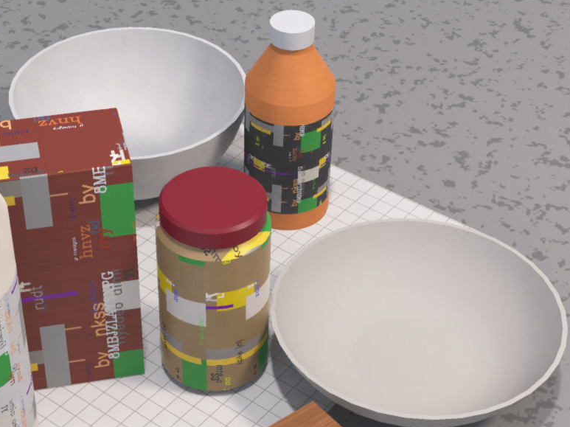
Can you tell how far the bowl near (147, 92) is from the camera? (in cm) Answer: 104 cm
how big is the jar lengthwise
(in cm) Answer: 14 cm
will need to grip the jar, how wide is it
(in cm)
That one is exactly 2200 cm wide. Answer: That 2200 cm doesn't fit this picture. I'd estimate 7 cm.
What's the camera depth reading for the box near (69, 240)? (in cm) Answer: 75 cm
